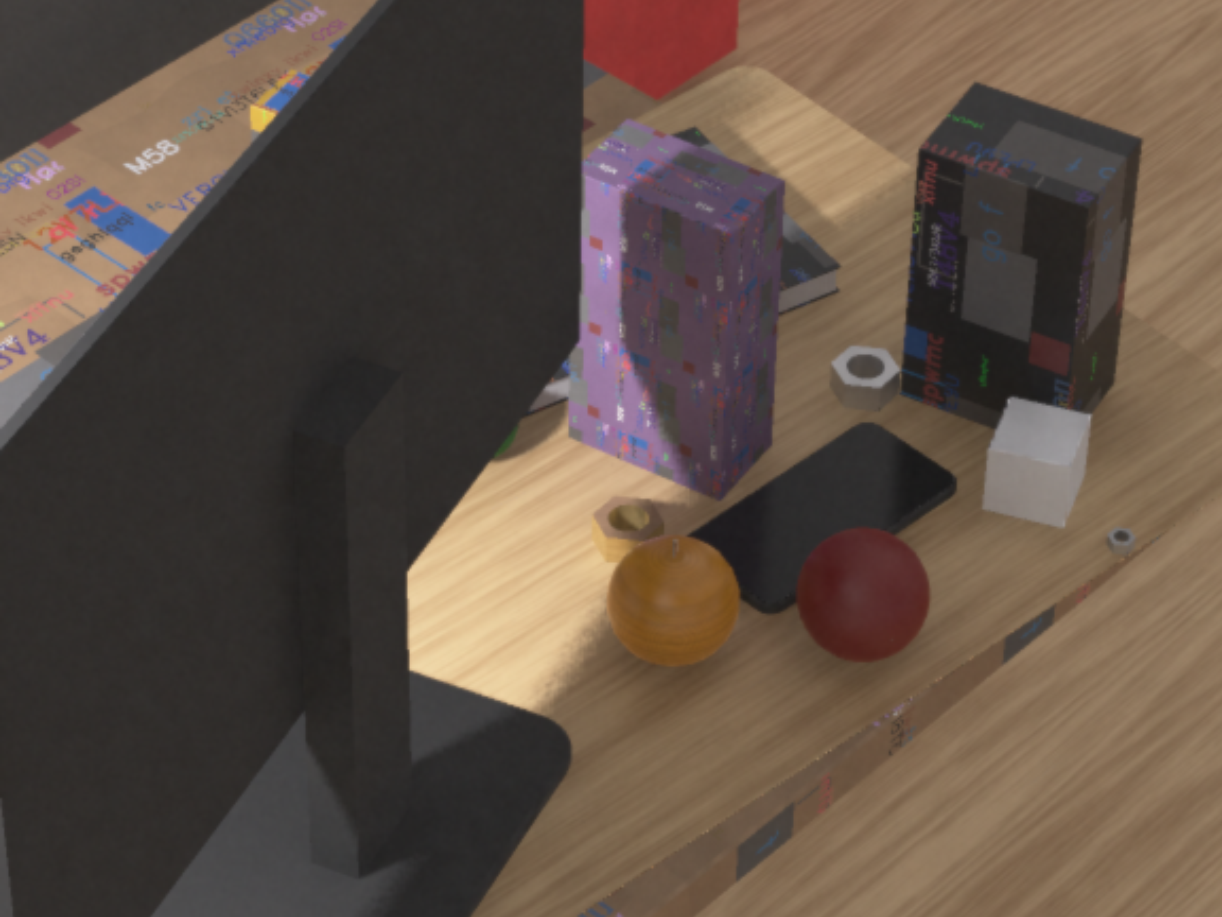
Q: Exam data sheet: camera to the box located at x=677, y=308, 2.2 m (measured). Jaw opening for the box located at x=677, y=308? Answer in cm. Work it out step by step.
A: Distance ~ 220.0 cm (given)
Opposite edges: (581, 303), (778, 316)
Size in the image = sqrt((778 - 581)**2 + (316 - 303)**2) = 197 px
Focal length ~ 4500 px
Real size = distance * size in the image / focal length = 220.0 * 197 / 4500 = 9.6 cm
